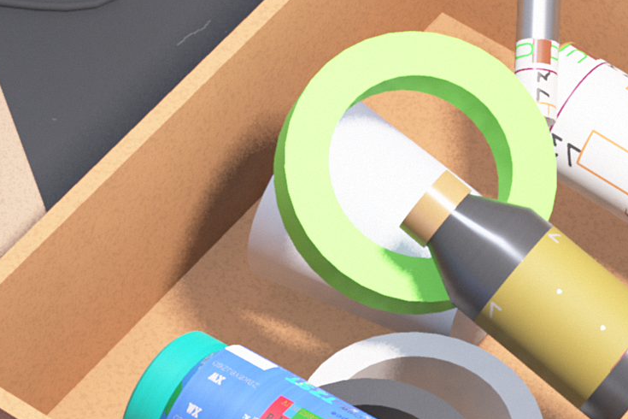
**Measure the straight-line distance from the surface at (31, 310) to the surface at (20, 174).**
roughly 0.2 feet

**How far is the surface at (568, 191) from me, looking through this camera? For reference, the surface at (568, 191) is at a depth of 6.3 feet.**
6.3 feet, going by the figure you gave.

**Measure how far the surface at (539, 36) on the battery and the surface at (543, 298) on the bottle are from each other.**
I get 0.5 feet.

